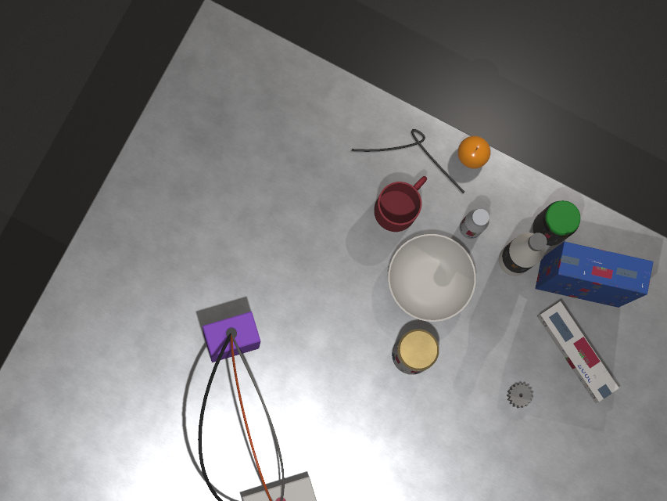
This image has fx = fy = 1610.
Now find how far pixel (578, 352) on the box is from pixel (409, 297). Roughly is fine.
I'd say 0.3 m.
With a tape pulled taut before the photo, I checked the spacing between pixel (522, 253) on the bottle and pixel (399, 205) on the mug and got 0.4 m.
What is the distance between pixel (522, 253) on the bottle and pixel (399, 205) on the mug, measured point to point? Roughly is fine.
That's given as 0.4 m.
